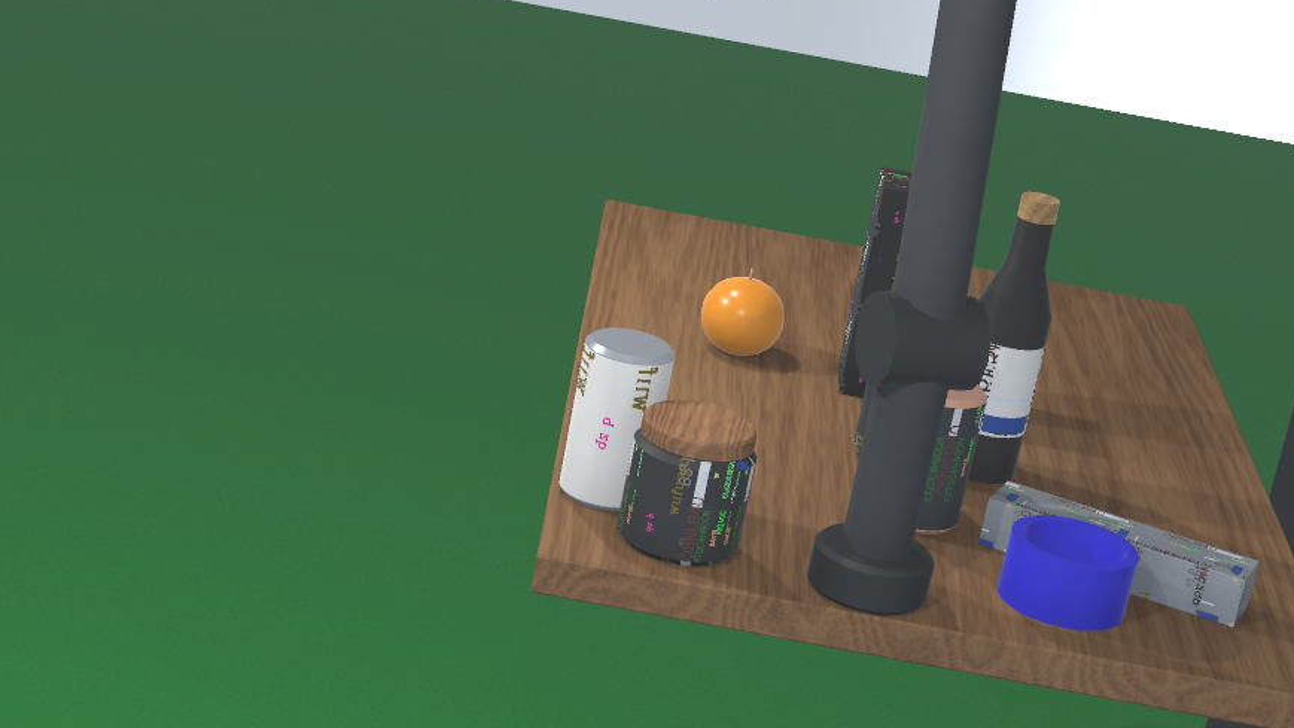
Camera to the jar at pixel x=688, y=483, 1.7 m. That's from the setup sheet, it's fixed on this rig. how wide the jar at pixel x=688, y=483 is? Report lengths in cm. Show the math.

Distance from the camera = 170.0 cm (given)
Edge pixels: (627, 471), (748, 495)
Size in pixels = sqrt((748 - 627)**2 + (495 - 471)**2) = 123 px
Focal length ~ 2920 px
True size = distance from the camera * size in pixels / focal length = 170.0 * 123 / 2920 = 7.2 cm
